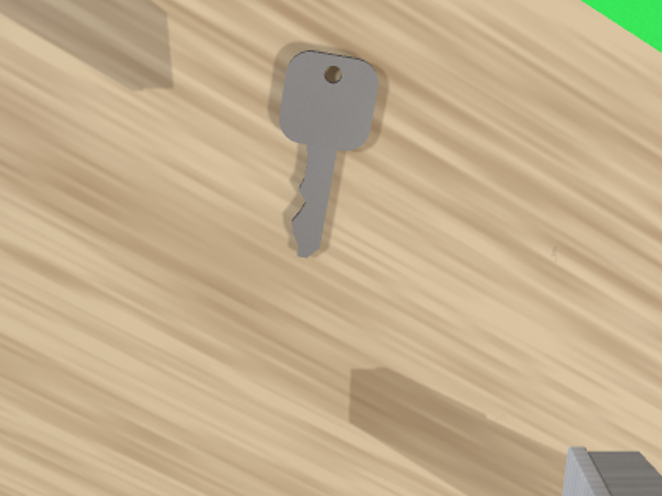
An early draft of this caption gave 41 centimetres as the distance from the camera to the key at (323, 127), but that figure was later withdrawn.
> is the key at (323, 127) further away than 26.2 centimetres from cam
No
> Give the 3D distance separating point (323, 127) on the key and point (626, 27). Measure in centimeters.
7.1 centimetres
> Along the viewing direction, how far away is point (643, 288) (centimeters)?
19.3 centimetres
